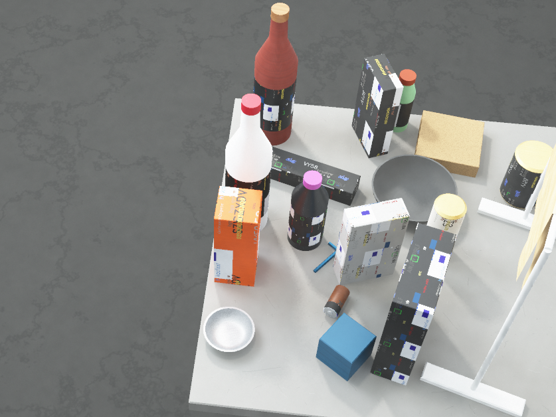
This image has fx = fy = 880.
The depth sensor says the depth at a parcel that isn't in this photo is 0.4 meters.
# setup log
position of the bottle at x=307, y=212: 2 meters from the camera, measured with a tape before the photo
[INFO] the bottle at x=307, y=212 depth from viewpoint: 2 meters
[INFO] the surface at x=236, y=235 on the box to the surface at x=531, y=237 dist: 0.6 meters
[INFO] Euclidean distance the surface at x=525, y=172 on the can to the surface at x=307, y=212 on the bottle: 0.54 meters
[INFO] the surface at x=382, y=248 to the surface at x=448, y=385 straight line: 0.33 meters
